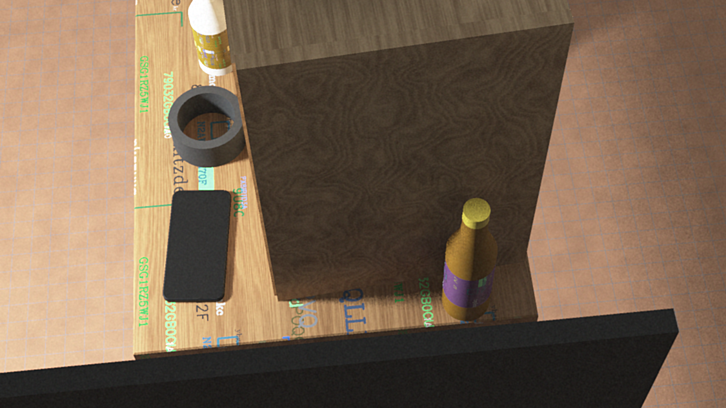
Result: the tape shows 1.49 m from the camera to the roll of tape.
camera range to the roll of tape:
1.49 m
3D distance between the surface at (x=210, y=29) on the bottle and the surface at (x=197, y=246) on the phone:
0.26 m
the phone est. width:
0.07 m
